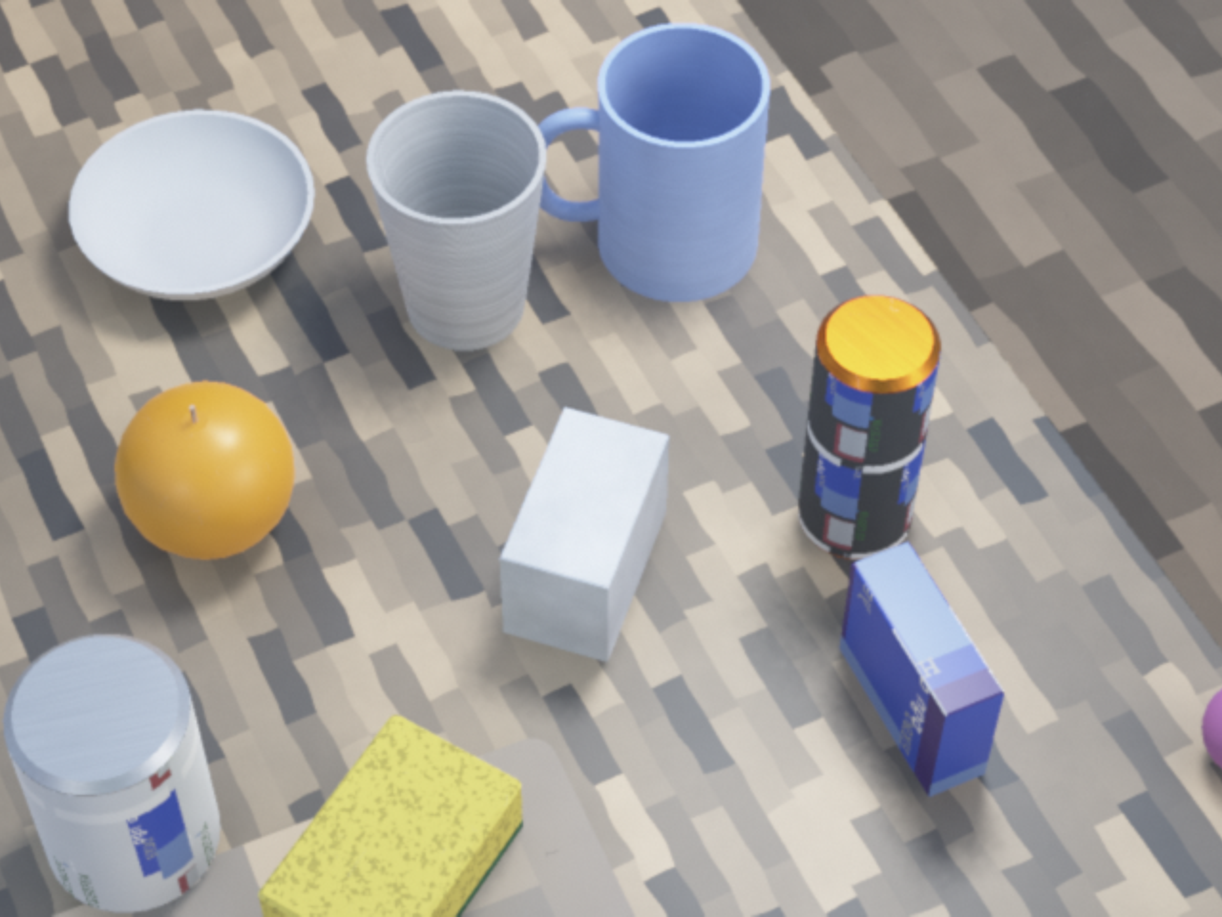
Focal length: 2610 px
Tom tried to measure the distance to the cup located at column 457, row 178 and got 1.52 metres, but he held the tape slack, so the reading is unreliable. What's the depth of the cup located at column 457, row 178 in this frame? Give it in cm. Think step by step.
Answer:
Physical size: about 12.3 cm
Edge pixels: (439, 94), (505, 337)
Size in the image = sqrt((505 - 439)^2 + (337 - 94)^2) = 252 px
Depth = focal length * physical size / size in the image = 2610 * 12.3 / 252 = 127.4 cm
